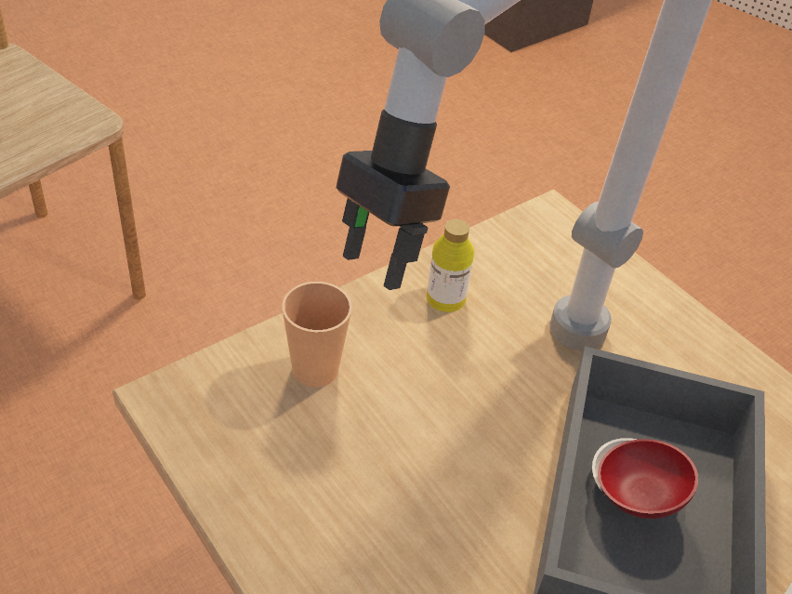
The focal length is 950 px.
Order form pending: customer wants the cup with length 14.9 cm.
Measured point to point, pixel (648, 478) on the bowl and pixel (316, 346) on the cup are 38.8 cm apart.
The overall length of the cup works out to 12.2 cm.
